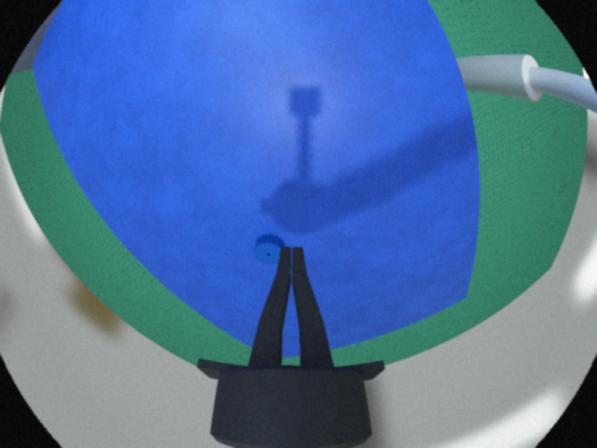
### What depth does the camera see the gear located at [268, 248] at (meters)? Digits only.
0.294

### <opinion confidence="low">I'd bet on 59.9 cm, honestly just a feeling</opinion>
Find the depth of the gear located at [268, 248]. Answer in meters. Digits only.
0.294

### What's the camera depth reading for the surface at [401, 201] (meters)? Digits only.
0.271

